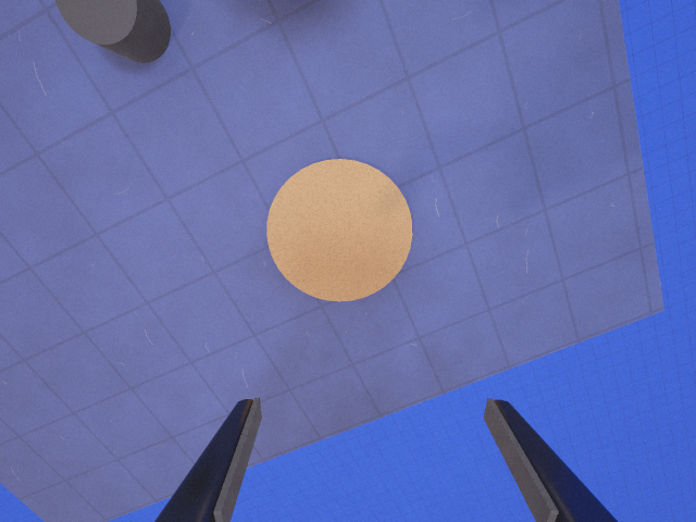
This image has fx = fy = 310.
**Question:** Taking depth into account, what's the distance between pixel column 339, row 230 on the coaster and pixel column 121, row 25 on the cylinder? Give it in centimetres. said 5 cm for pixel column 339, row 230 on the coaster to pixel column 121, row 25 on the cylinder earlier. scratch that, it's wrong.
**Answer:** 14.8 centimeters

